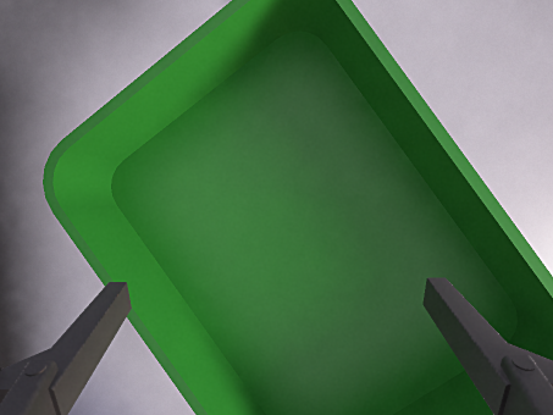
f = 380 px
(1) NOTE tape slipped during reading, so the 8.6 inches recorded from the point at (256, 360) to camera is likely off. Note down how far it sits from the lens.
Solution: 10.6 inches
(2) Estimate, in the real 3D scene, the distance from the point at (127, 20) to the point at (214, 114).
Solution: 3.7 inches
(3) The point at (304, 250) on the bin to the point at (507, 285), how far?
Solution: 5.1 inches
